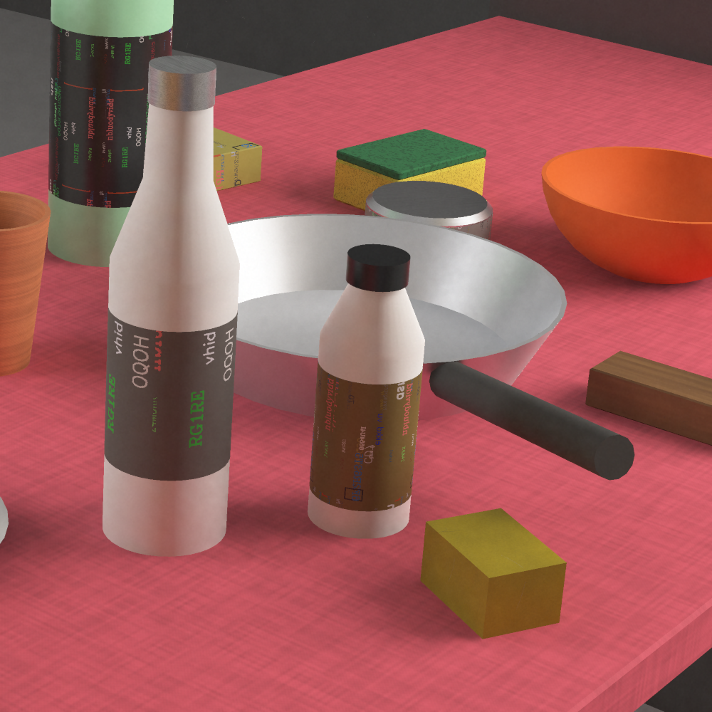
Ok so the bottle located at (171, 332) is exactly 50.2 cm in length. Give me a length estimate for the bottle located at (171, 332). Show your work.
True size = 50.2 cm (given)
No estimate is needed, so the answer is 50.2 cm.
